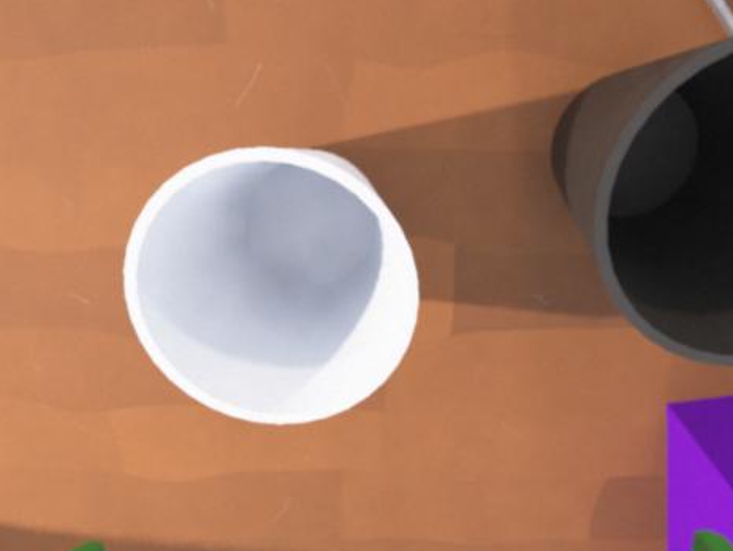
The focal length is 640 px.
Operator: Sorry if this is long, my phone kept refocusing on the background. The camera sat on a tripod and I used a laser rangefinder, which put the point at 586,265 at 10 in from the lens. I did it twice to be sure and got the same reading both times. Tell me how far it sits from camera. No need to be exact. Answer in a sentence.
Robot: The depth at the point at 586,265 is 10 in.
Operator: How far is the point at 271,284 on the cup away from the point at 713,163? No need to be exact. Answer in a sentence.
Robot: A straight line from the point at 271,284 on the cup to the point at 713,163 would be 7 in long.
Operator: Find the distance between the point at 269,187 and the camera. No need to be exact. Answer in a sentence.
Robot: The z-distance from the camera to the point at 269,187 is 10 in.
